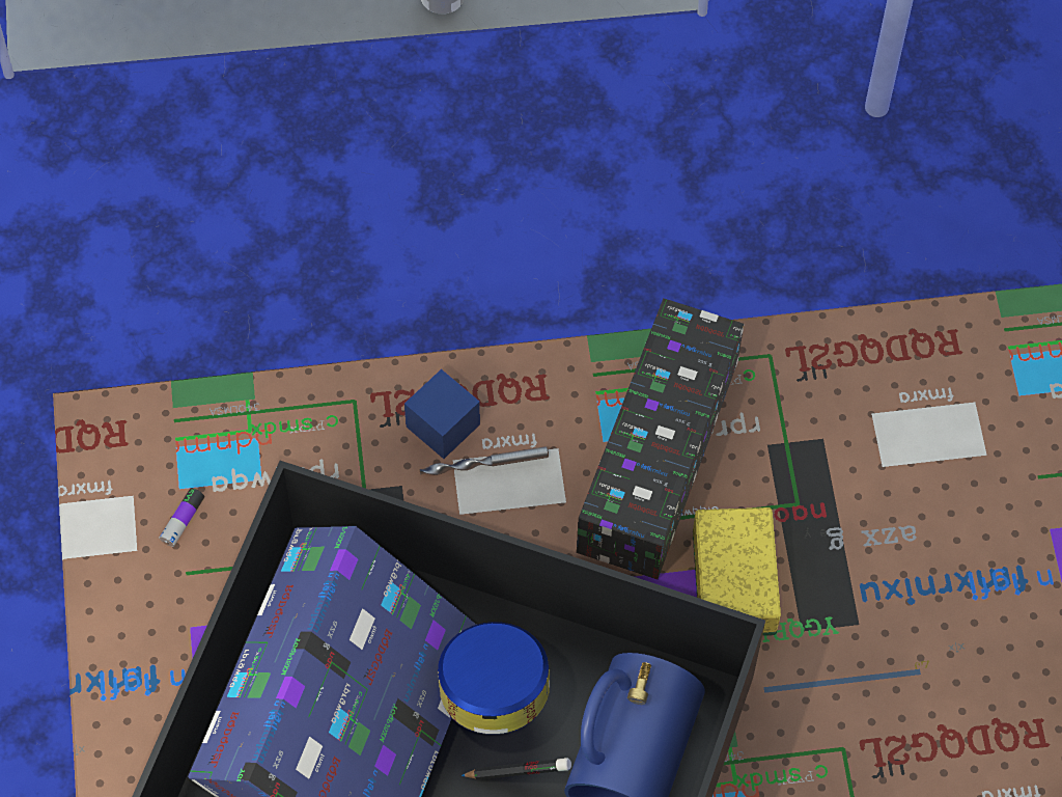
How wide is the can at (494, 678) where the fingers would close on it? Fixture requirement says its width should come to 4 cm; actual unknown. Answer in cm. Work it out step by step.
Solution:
Distance from the camera ~ 214.9 cm
Edges: (439, 684), (548, 672)
Size in pixels = sqrt((548 - 439)**2 + (684 - 672)**2) = 110 px
Focal length ~ 2820 px
Real size = distance from the camera * size in pixels / focal length = 214.9 * 110 / 2820 = 8.4 cm
